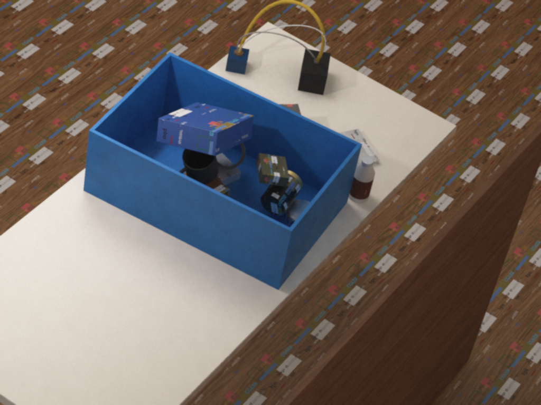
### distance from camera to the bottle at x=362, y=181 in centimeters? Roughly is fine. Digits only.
444

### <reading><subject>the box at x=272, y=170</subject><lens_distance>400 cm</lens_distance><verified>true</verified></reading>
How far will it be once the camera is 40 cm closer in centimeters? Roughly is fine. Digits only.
360

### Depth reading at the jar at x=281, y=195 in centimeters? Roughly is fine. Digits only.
401

